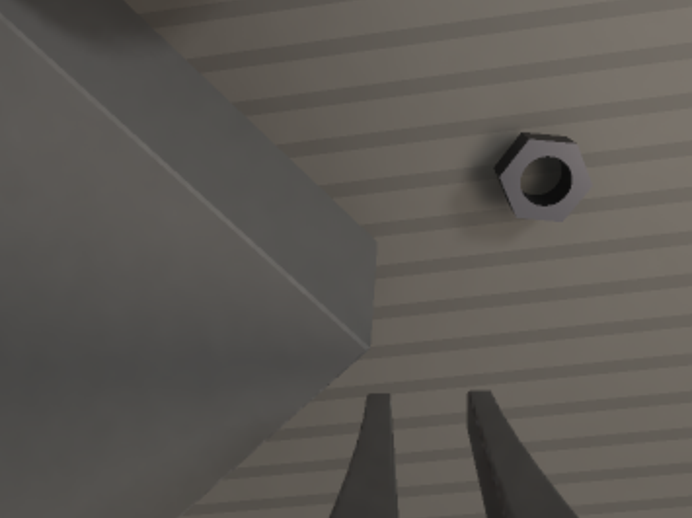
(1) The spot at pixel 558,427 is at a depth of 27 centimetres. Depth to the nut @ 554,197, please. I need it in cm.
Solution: About 22.7 centimetres
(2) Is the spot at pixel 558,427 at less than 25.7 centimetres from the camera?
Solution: No
